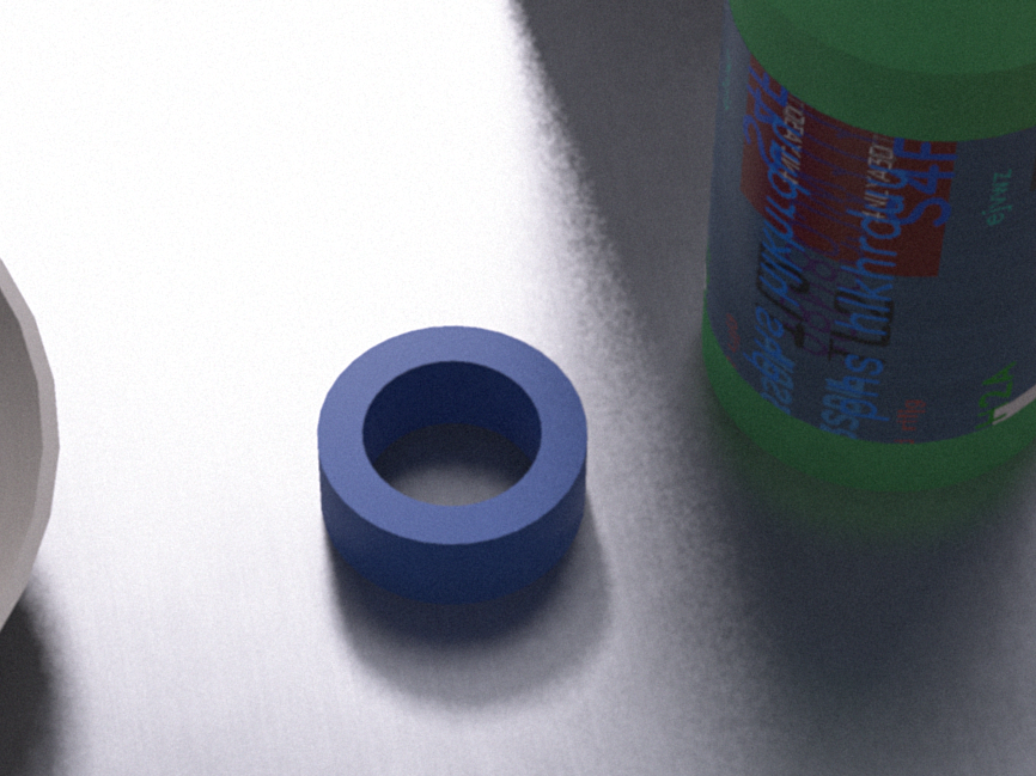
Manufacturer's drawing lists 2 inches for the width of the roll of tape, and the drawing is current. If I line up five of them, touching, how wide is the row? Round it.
10 inches
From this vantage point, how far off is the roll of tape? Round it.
32 inches
